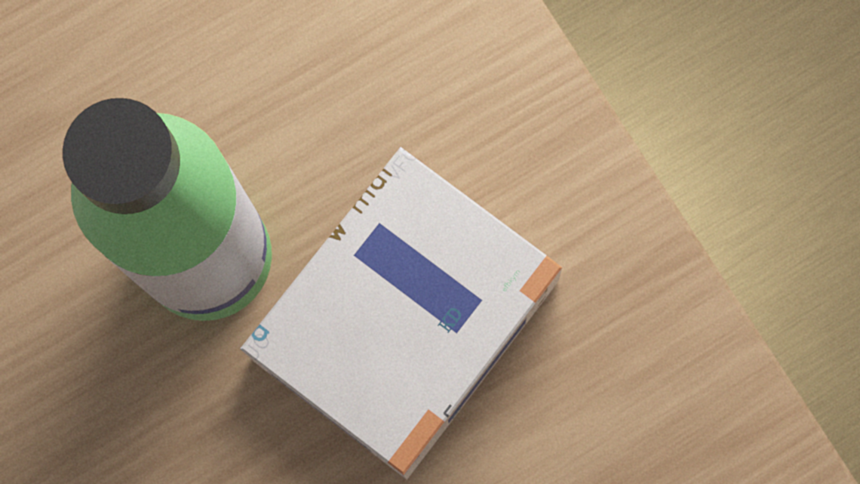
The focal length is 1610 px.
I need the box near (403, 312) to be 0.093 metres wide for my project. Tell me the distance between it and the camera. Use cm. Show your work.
Physical size ≈ 7.3 cm
Edges: (320, 247), (486, 375)
Size in pixels = √((486 - 320)² + (375 - 247)²) = 210 px
Distance = focal length × physical size / size in pixels = 1610 × 7.3 / 210 = 56.0 cm
